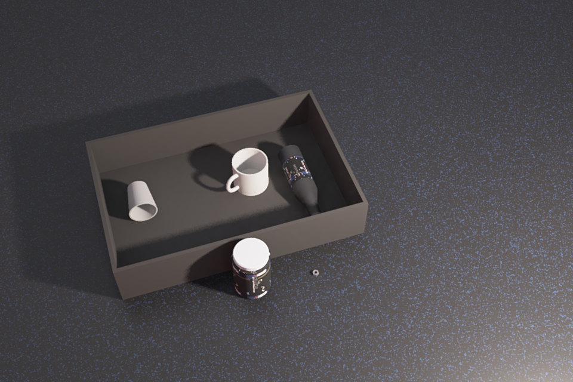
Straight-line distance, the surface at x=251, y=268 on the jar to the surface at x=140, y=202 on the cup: 36 centimeters.
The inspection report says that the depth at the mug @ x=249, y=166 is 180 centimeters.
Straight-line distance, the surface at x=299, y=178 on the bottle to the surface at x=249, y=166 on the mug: 15 centimeters.
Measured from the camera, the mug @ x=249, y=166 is 180 centimeters away.
